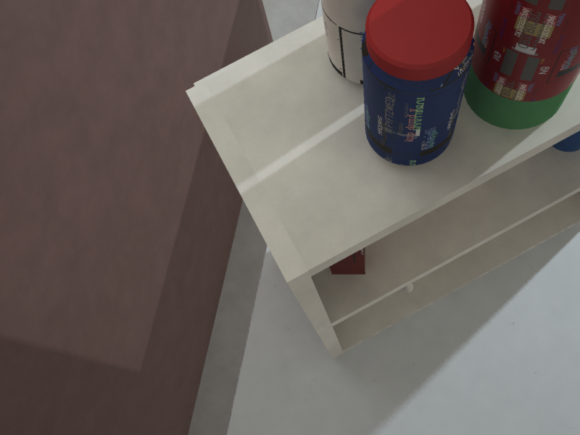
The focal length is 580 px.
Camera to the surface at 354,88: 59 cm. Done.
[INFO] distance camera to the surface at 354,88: 59 cm
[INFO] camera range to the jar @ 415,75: 41 cm
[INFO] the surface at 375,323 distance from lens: 105 cm
